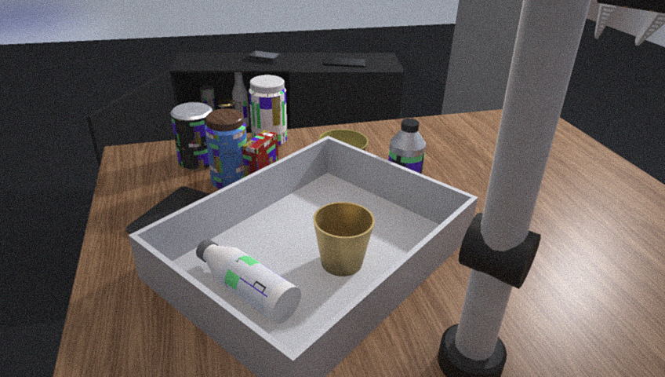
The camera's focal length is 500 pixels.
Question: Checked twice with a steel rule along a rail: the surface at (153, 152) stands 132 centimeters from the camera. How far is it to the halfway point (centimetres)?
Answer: 66 centimeters

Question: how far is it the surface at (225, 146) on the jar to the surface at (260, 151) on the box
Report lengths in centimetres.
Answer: 8 centimeters

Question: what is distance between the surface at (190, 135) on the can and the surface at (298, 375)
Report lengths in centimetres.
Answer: 70 centimeters

